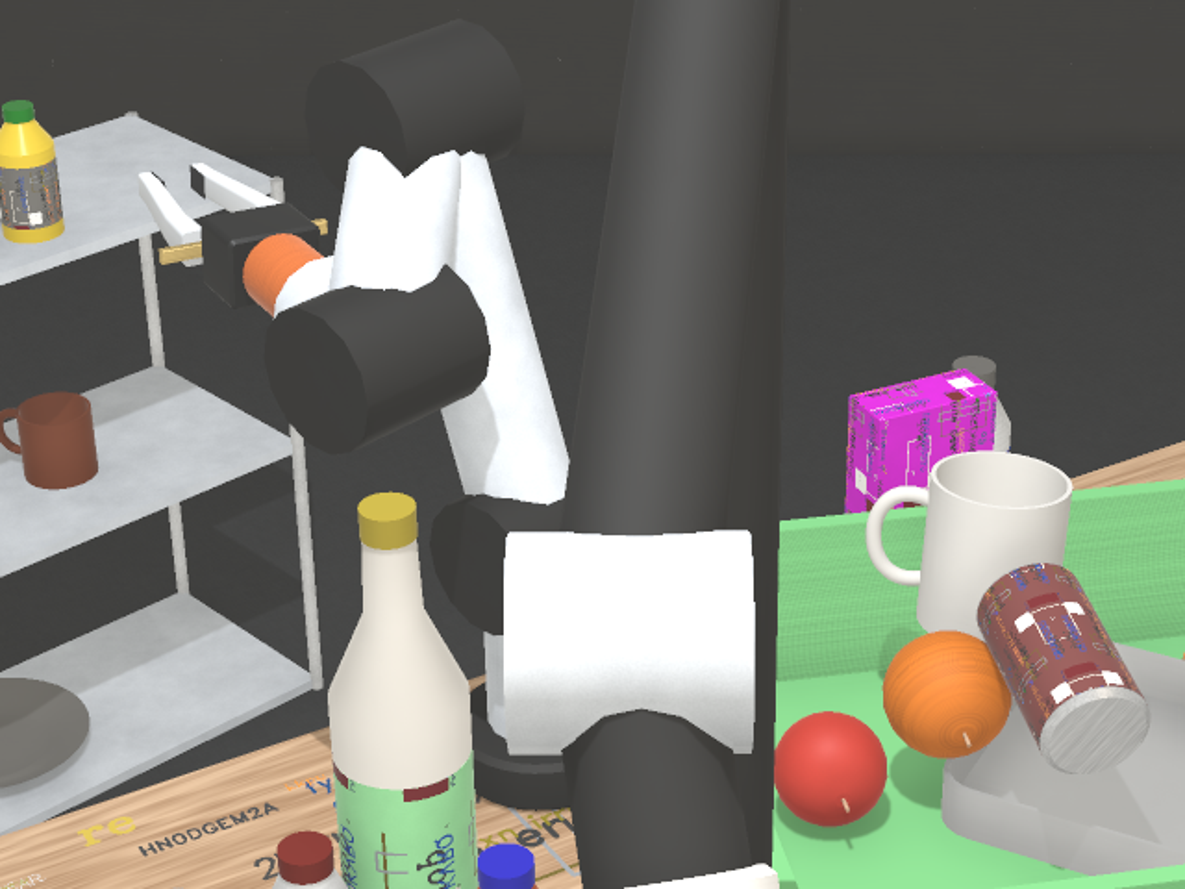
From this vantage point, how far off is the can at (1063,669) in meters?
1.44
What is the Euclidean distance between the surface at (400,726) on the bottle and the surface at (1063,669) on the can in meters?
0.39
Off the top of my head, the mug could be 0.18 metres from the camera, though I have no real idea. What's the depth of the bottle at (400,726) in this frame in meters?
1.32
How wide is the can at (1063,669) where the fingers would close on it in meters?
0.06
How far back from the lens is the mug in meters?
1.53
